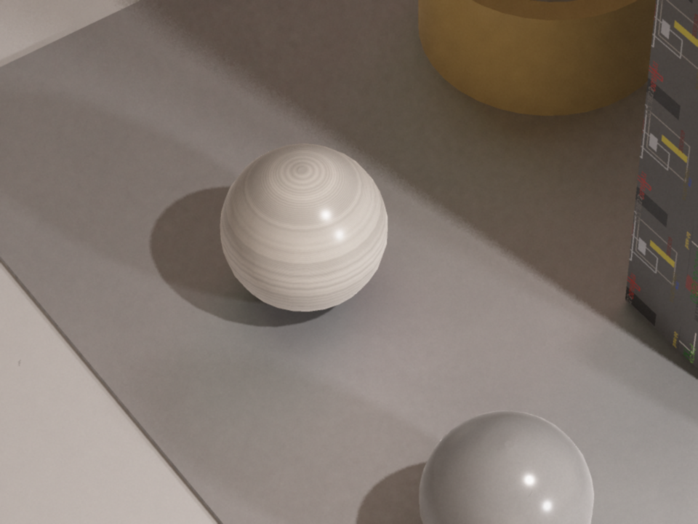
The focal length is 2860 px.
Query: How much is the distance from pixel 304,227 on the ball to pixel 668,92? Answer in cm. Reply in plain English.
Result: About 13 cm, straight-line.
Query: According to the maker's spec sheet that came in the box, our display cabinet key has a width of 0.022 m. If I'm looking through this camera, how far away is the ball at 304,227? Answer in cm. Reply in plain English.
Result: 93.8 cm, roughly.
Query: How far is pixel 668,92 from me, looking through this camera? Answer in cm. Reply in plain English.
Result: Pixel 668,92 sits about 89.4 cm away.
